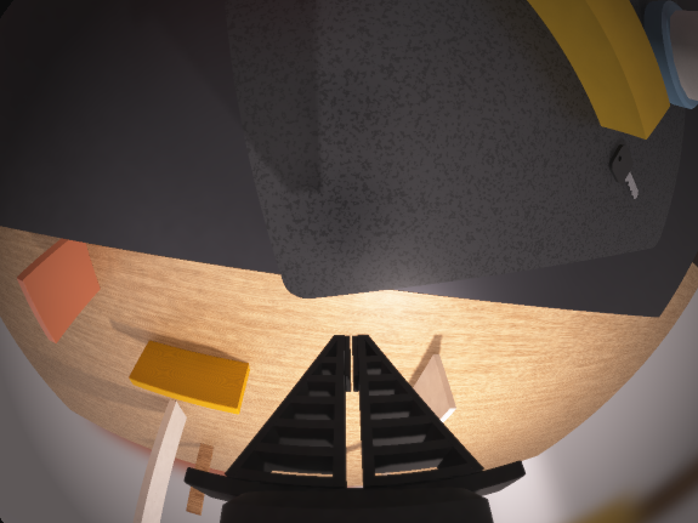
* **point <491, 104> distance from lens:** 0.105 meters
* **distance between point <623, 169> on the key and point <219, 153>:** 0.25 meters
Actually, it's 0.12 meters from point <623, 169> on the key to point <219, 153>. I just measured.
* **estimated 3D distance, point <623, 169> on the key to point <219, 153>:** 0.12 meters
